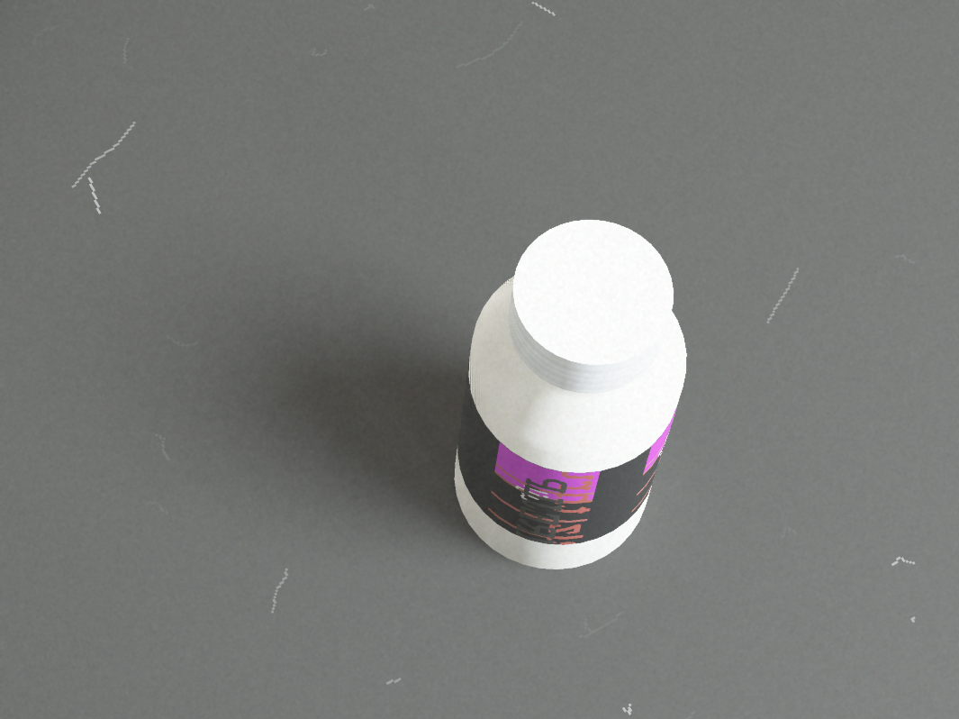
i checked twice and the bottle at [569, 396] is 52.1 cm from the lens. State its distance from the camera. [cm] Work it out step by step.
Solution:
Distance from the camera: about 52.1 cm (given)
No estimate is needed, so the answer is 52.1 cm.
